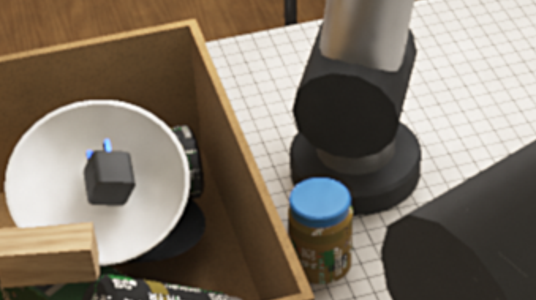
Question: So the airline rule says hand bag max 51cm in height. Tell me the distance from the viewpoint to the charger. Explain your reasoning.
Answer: True span ≈ 4.4 cm
Opposite edges: (83, 178), (132, 169)
Span in the image = √((132 - 83)² + (178 - 169)²) = 50 px
Focal length ≈ 1270 px
Distance = focal length × true span / span in the image = 1270 × 4.4 / 50 = 111.8 cm
